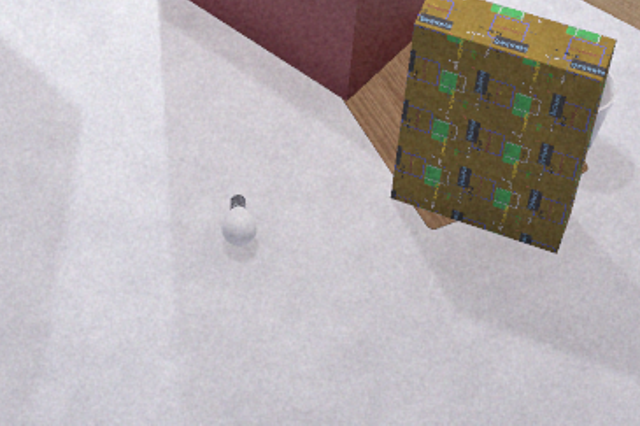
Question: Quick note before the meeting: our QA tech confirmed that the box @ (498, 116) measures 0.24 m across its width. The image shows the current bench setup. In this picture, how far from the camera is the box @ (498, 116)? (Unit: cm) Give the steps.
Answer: Physical span = 24.0 cm (your figure)
Edge pixels: (405, 92), (588, 147)
Span in the image = sqrt((588 - 405)^2 + (147 - 92)^2) = 191 px
Focal length: about 1760 px
Distance from the camera = focal length * physical span / span in the image = 1760 * 24.0 / 191 = 221.2 cm
